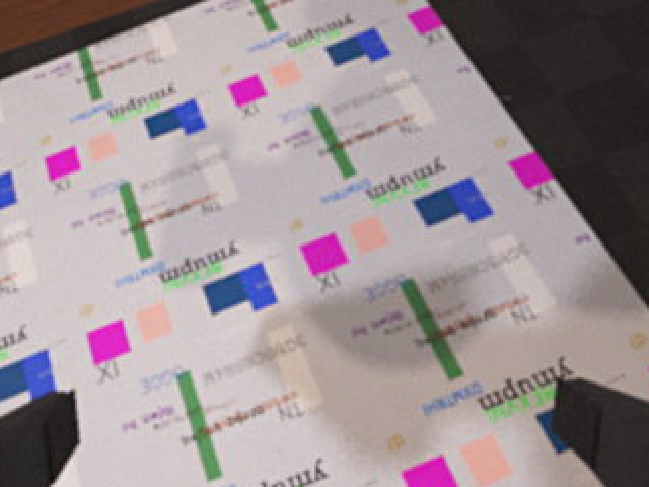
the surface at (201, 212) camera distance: 19.8 cm
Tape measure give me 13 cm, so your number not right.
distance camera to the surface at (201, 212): 13 cm
